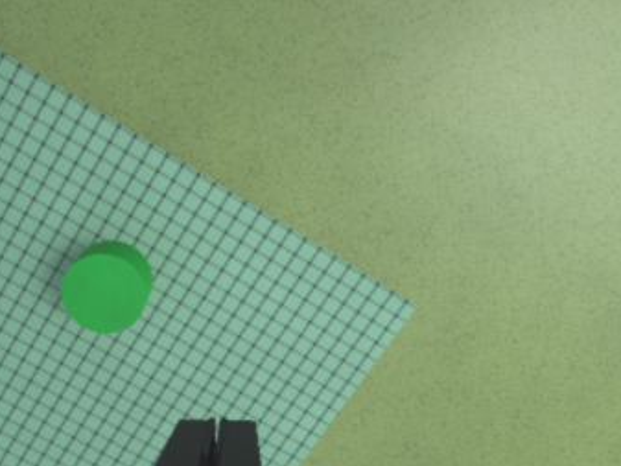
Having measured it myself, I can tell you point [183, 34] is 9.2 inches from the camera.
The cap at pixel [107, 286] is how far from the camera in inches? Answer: Roughly 9.4 inches
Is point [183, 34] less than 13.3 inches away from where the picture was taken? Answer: Yes
